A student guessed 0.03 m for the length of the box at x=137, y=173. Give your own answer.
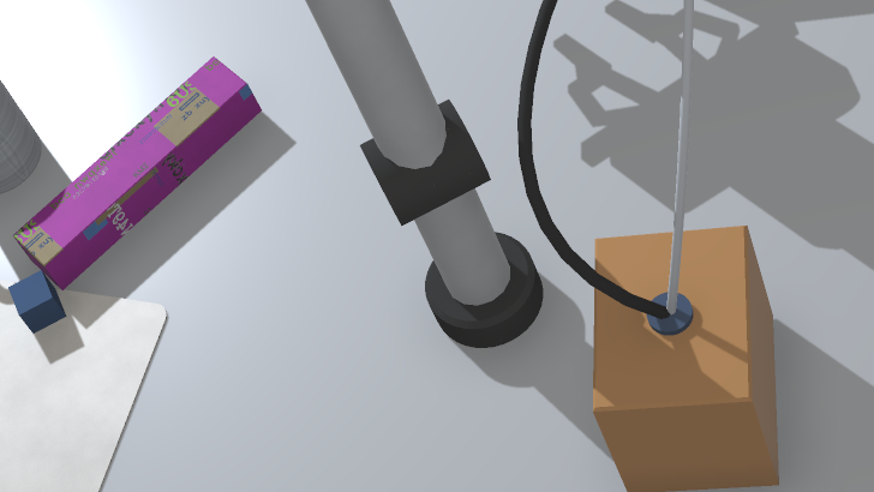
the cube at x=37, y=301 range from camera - 1.77 m
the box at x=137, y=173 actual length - 0.21 m
